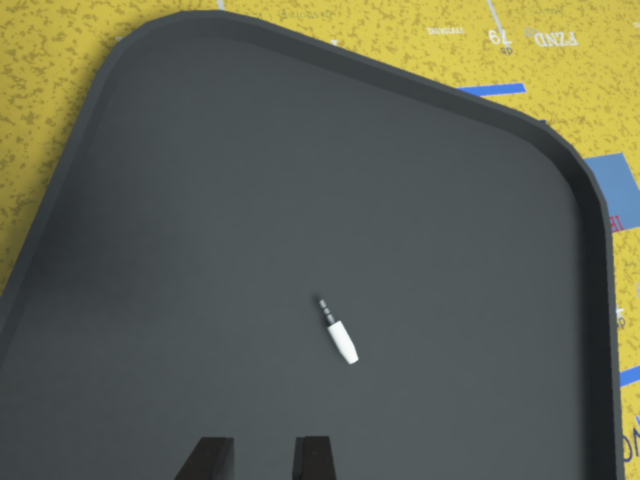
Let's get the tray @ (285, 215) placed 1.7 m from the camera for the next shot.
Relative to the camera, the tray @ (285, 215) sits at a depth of 0.26 m.
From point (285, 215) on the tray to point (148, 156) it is 0.08 m.
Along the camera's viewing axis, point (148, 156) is 0.25 m out.
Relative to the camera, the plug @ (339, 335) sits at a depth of 0.24 m.
